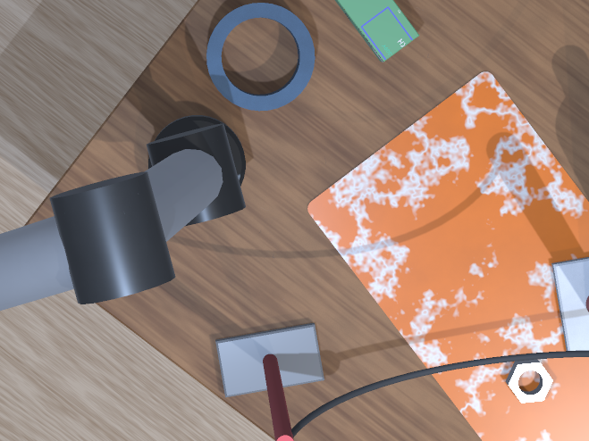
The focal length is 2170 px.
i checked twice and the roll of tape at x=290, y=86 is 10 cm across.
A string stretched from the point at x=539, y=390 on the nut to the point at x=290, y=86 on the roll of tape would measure 38 cm.
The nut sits 206 cm from the camera.
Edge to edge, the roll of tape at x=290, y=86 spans 10 cm.
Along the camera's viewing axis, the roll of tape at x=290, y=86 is 202 cm out.
